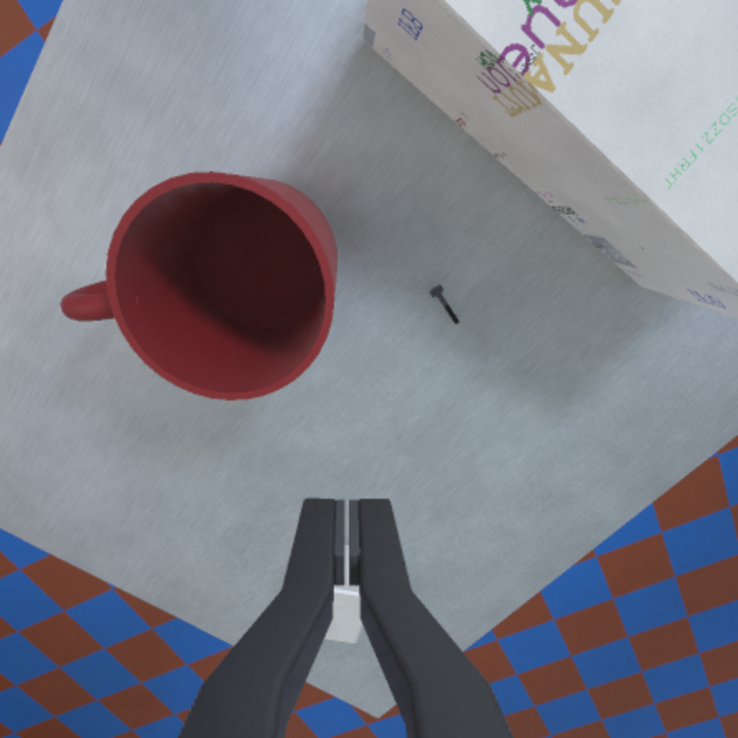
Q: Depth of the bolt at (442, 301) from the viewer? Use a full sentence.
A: The z-distance from the camera to the bolt at (442, 301) is 25.8 centimetres.
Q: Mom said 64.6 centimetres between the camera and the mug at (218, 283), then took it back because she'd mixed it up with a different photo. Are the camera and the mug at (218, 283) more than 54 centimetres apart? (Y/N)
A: N
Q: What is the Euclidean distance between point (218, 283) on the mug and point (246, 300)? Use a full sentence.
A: Taking depth into account, point (218, 283) on the mug and point (246, 300) are 1.6 centimetres apart.
